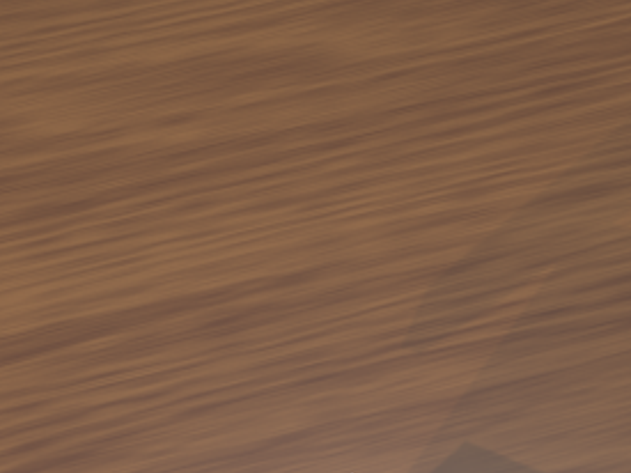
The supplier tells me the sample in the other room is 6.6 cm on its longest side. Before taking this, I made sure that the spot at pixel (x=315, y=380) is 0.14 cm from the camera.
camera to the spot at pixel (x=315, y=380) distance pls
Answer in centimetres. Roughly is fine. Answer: 0.14 cm can't be right. It looks like about 22 cm.
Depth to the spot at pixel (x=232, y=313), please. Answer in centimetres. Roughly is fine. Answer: Looks like 23 cm.
